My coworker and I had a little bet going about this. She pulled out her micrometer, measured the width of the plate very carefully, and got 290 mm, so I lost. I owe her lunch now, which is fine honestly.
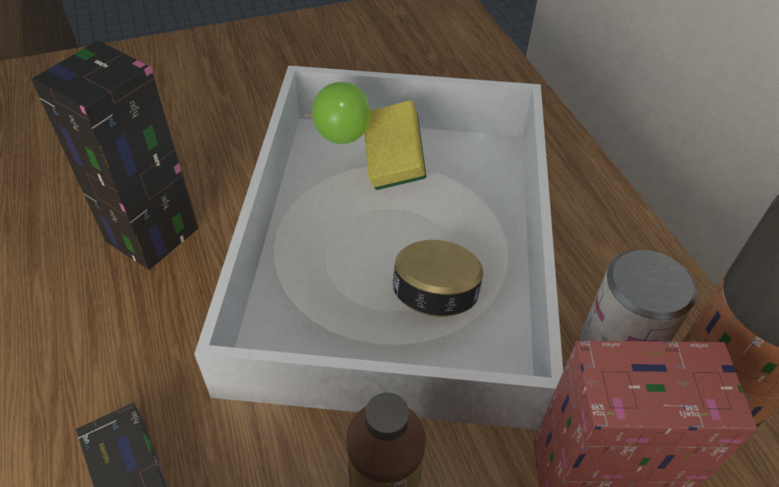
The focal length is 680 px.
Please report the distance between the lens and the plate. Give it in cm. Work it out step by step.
Physical size ≈ 29.0 cm (given)
Edges: (273, 250), (507, 262)
Size in pixels = √((507 − 273)² + (262 − 250)²) = 234 px
Depth = focal length × physical size ÷ size in pixels = 680 × 29.0 ÷ 234 = 84.3 cm
